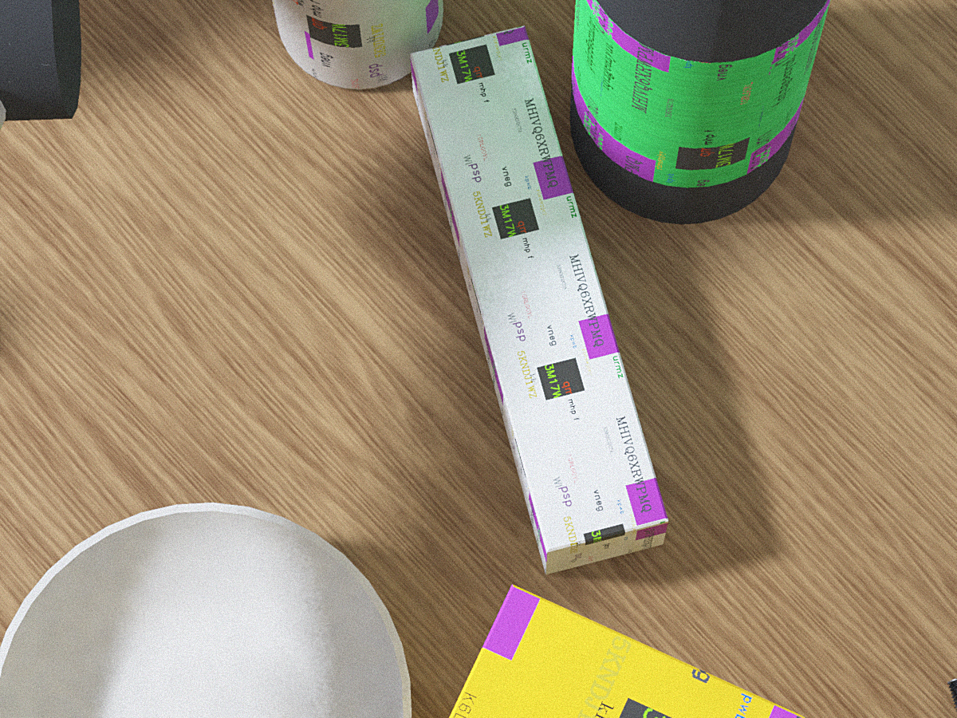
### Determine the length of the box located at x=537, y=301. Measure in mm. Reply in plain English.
Approximately 204 millimetres.

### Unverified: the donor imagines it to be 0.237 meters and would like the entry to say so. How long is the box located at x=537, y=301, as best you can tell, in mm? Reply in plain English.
About 204 millimetres.

